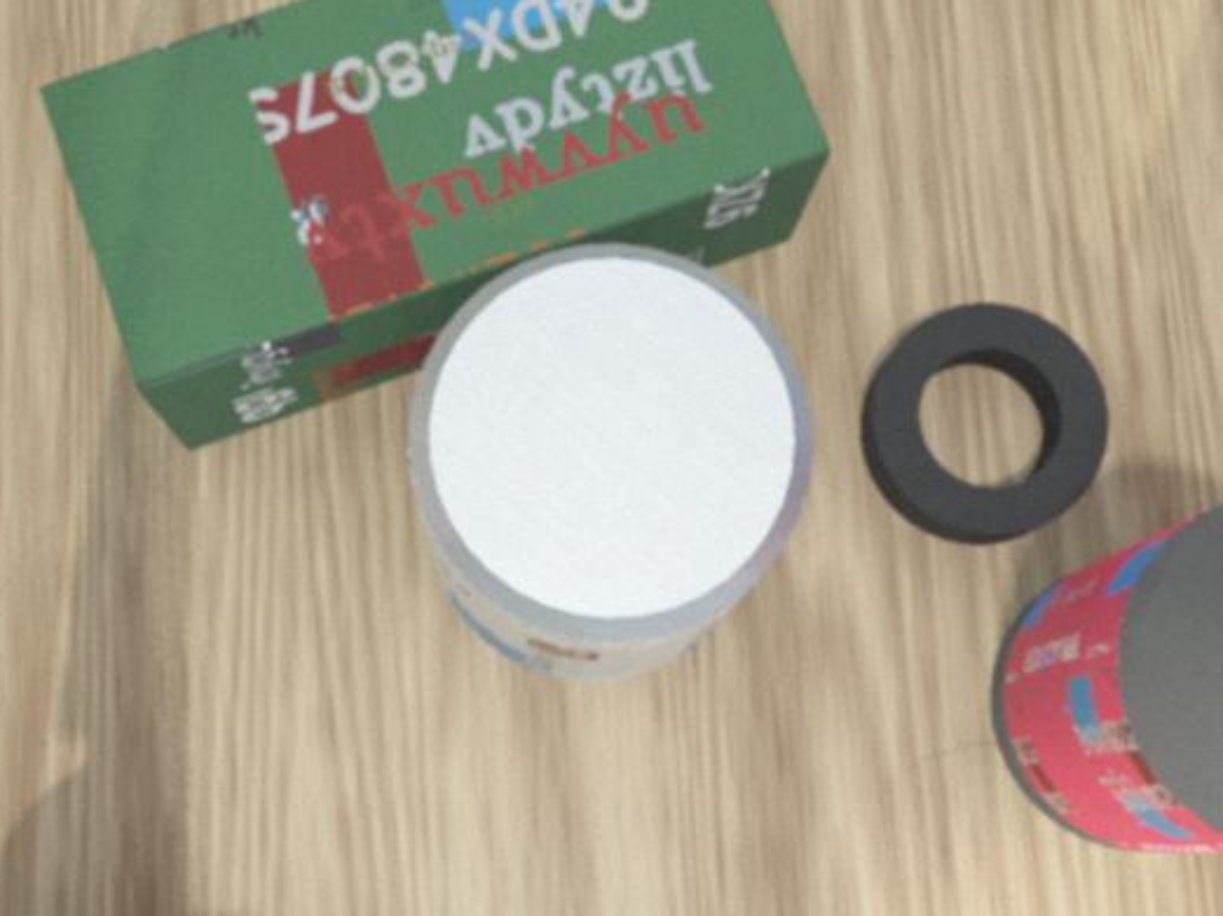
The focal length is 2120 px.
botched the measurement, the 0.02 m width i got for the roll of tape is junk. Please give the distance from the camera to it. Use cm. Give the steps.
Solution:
Actual size ≈ 5.6 cm
Opposite edges: (897, 513), (1072, 337)
Apparent size = √((1072 − 897)² + (513 − 337)²) = 248 px
Depth = focal length × actual size ÷ apparent size = 2120 × 5.6 ÷ 248 = 47.9 cm
